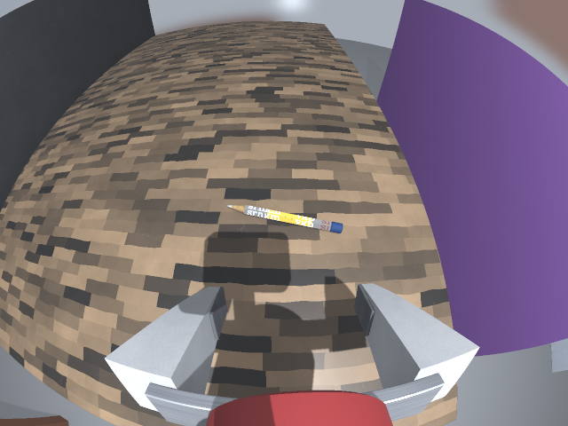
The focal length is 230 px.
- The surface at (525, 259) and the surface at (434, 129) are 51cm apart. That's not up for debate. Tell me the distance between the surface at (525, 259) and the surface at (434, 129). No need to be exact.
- 51cm
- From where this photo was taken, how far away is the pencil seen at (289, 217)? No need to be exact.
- 22cm
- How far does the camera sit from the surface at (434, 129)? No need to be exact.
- 62cm
